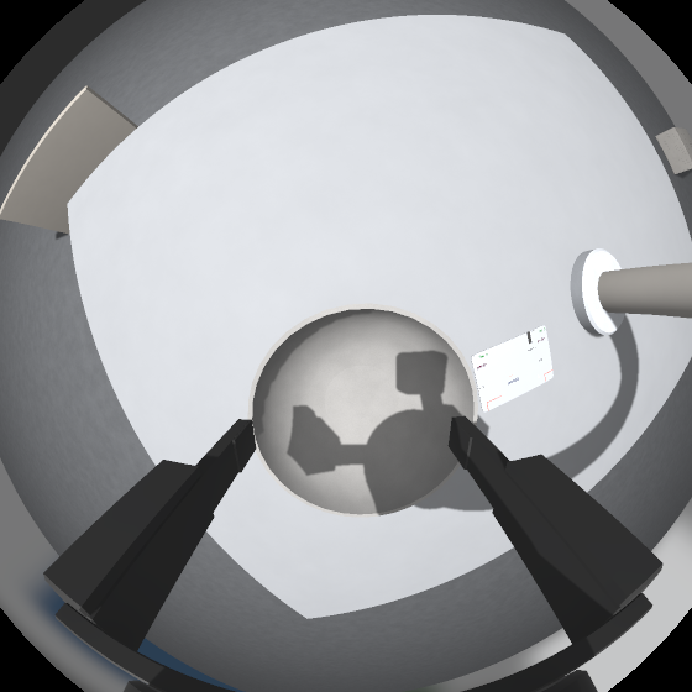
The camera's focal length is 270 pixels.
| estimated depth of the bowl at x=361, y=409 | 208mm |
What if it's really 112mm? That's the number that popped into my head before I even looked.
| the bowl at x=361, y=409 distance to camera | 208mm |
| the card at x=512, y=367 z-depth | 206mm |
